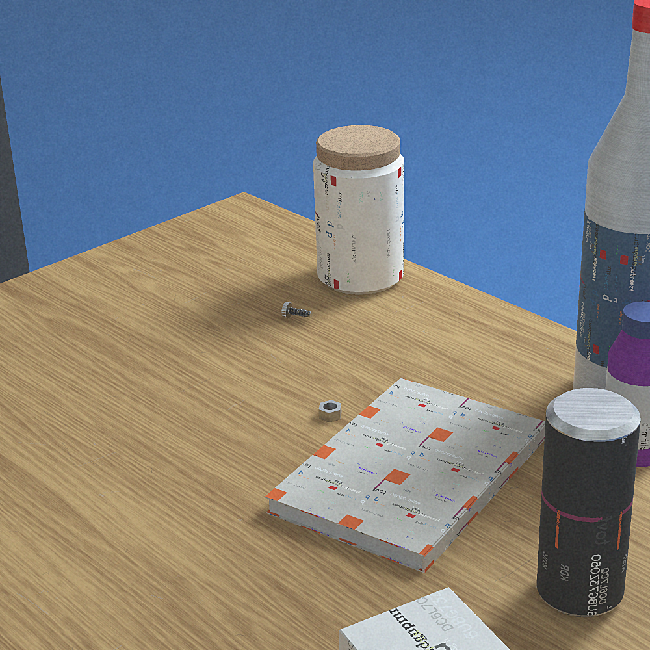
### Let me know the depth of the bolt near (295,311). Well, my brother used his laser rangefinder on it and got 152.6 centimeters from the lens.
152.6 centimeters

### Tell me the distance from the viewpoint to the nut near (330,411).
Approximately 134.1 centimeters

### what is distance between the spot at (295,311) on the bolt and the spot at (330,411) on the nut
Approximately 21.4 centimeters

